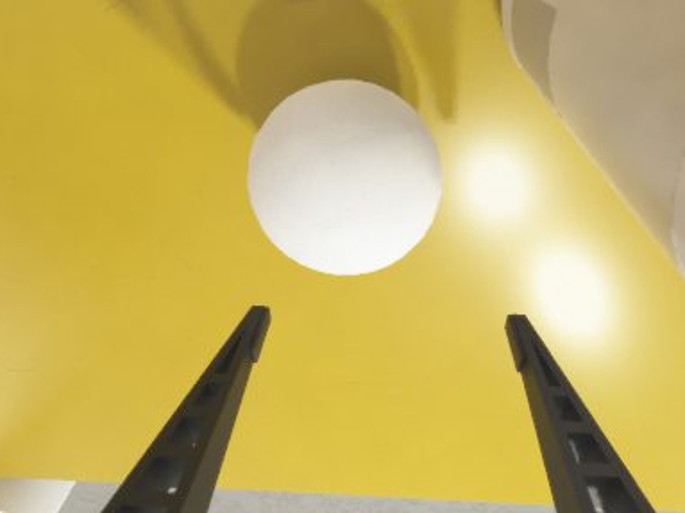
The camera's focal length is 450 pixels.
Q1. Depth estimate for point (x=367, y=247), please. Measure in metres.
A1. 0.115

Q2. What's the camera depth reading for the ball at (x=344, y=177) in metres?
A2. 0.106

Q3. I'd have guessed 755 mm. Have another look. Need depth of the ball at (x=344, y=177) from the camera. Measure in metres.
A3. 0.106

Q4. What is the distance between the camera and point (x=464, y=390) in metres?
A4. 0.233

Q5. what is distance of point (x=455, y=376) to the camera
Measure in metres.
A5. 0.227

